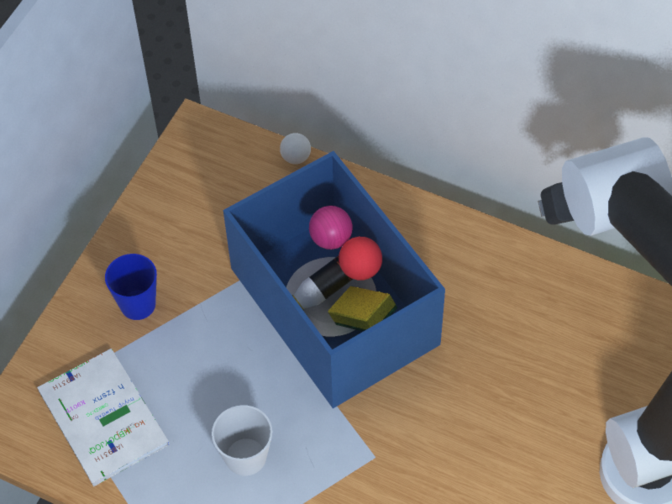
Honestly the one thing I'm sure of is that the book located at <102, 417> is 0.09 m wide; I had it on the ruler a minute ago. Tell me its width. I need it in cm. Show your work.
Actual size = 9.0 cm (as stated)
There's nothing to calculate: the width is 9.0 cm.
